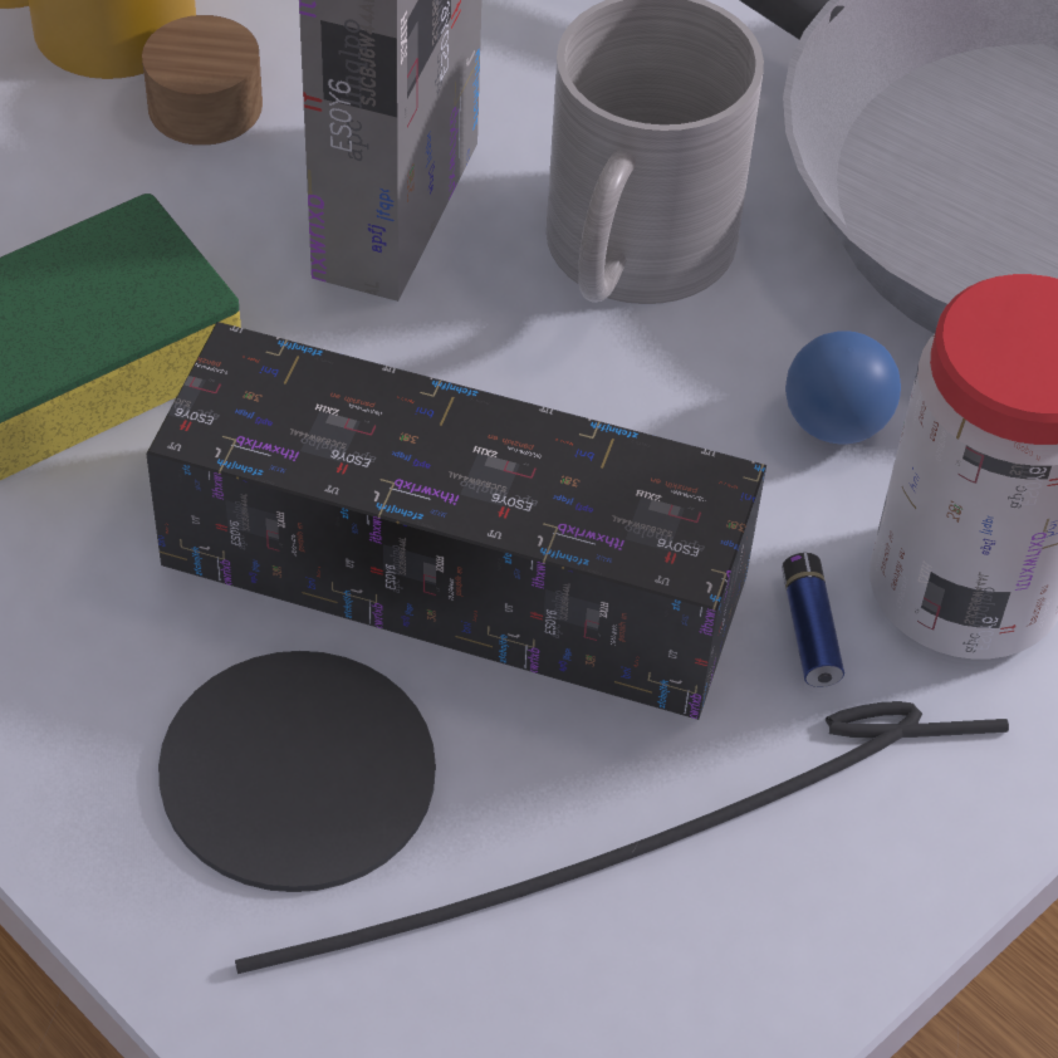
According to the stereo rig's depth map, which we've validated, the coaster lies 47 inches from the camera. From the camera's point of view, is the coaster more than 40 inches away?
Yes.
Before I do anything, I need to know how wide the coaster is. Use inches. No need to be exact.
Approximately 5 inches.
